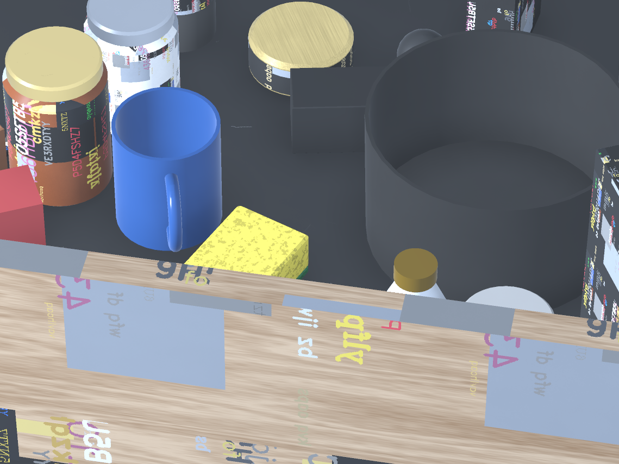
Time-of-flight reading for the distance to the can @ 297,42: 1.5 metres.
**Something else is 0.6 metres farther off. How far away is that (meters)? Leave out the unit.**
2.1

